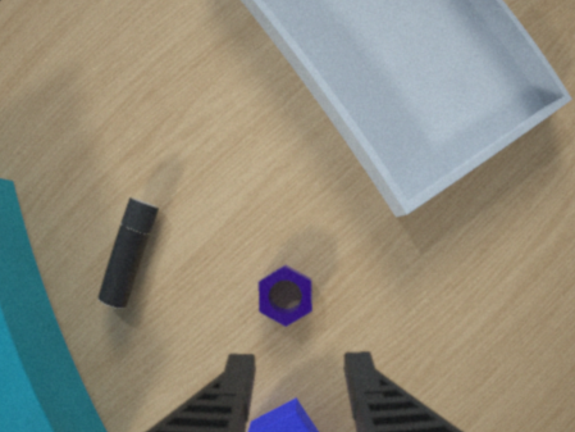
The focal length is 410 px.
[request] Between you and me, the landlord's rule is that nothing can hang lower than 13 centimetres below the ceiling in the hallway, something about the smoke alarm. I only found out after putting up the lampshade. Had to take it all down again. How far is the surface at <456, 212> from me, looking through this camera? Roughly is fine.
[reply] around 26 centimetres
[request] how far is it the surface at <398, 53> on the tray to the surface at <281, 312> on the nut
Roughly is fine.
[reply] around 19 centimetres
